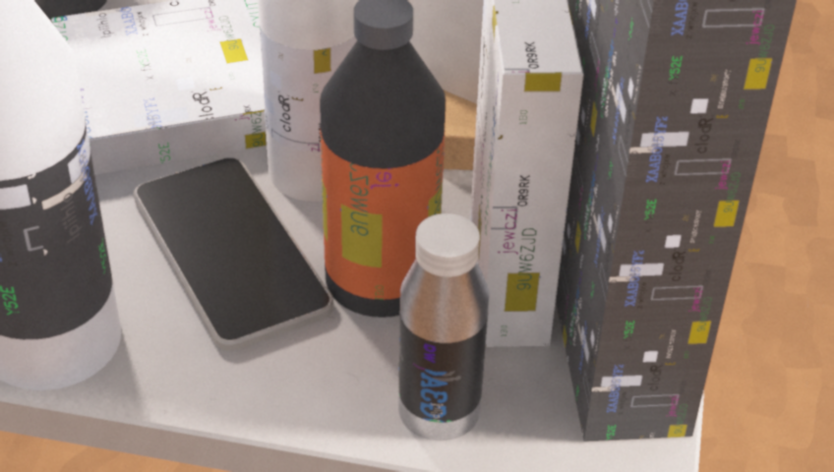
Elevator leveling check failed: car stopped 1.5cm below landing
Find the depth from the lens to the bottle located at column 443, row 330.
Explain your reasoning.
Physical span ≈ 4.3 cm
Edges: (399, 325), (486, 328)
Apparent span = √((486 - 399)² + (328 - 325)²) = 87 px
Focal length ≈ 1470 px
Distance = focal length · physical span / apparent span = 1470 · 4.3 / 87 = 72.7 cm
